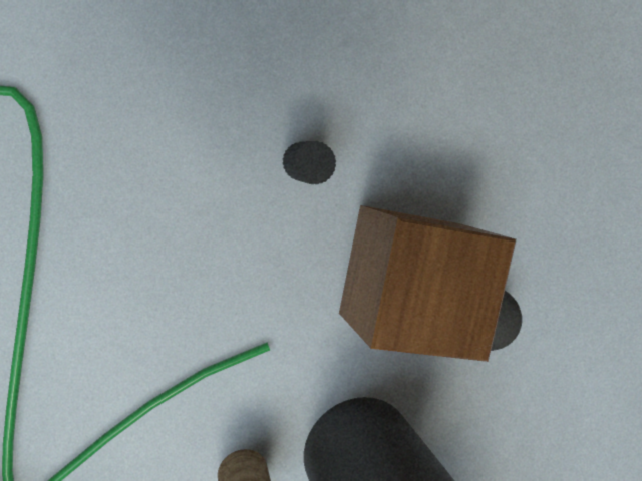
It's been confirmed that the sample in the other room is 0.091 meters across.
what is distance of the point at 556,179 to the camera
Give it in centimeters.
About 27.8cm.
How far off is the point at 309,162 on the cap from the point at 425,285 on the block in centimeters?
About 6.5cm.
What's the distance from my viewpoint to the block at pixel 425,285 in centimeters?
About 21.5cm.
